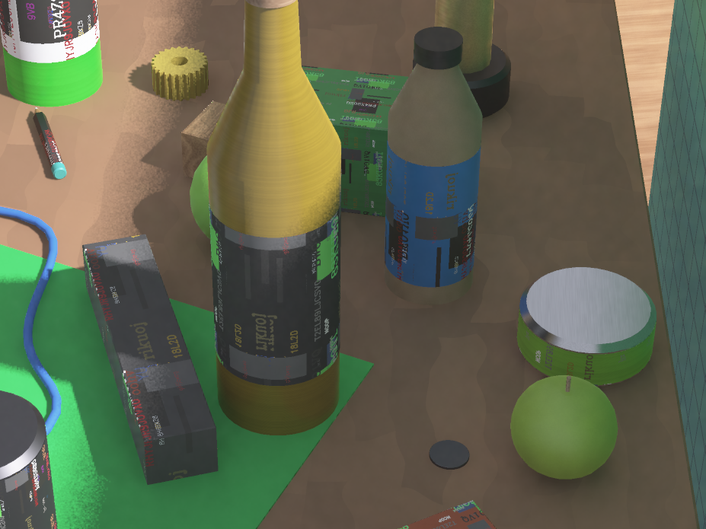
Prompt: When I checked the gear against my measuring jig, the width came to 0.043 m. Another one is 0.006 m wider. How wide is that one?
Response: That comes to 0.049 m.

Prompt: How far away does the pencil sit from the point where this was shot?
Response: That's 1.367 m.

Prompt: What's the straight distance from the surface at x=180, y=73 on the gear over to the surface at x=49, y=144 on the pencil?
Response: It comes to 0.122 m.

